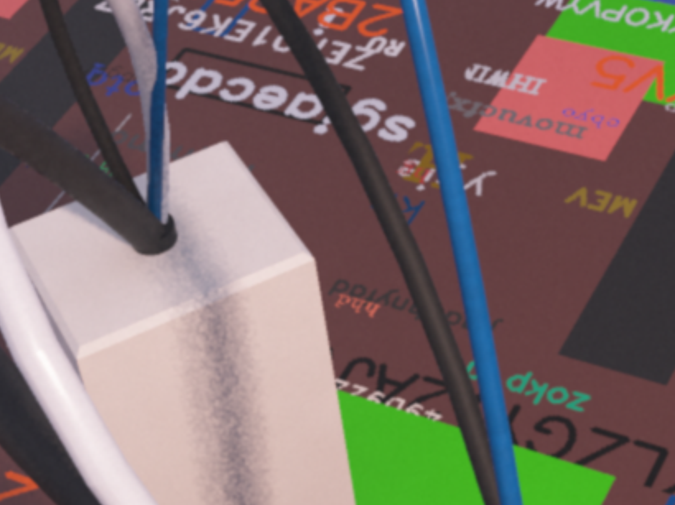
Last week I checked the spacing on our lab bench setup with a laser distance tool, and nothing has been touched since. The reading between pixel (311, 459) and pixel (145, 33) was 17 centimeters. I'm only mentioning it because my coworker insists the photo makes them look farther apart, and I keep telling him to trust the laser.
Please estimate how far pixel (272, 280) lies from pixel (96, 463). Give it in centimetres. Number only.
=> 28.5
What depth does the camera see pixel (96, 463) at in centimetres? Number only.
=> 27.4
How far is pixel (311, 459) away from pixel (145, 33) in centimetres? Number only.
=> 17
